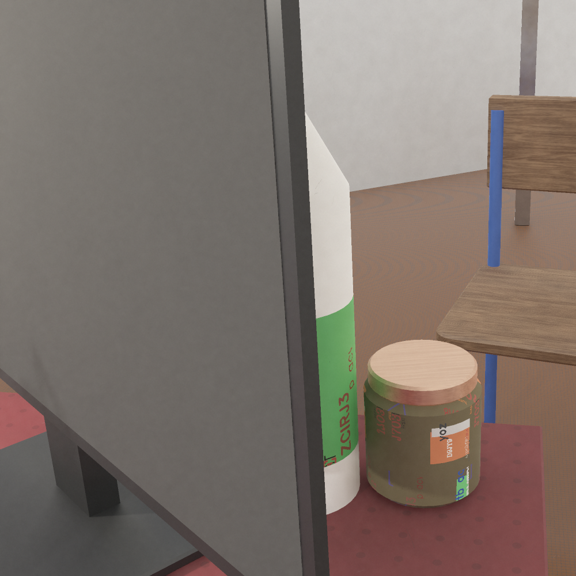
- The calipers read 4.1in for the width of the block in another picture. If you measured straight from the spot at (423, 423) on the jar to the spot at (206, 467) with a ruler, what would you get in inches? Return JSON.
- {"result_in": 8.5}
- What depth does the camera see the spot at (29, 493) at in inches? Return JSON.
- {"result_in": 27.5}
